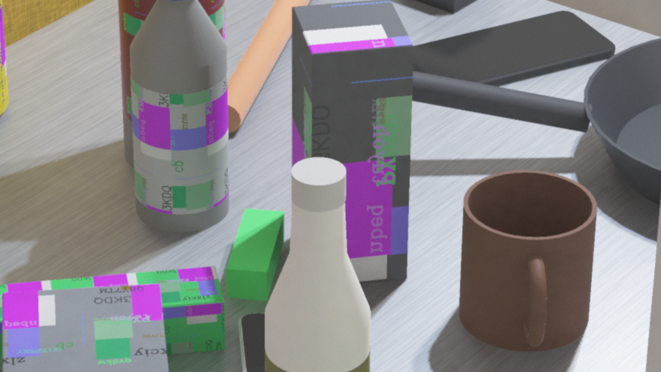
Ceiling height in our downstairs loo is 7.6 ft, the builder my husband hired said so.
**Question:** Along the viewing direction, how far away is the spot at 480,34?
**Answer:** around 6.4 ft

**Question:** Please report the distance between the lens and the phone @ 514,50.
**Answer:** around 6.3 ft

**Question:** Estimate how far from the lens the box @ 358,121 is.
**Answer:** around 5.2 ft

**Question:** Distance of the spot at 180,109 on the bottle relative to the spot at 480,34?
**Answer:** around 1.2 ft

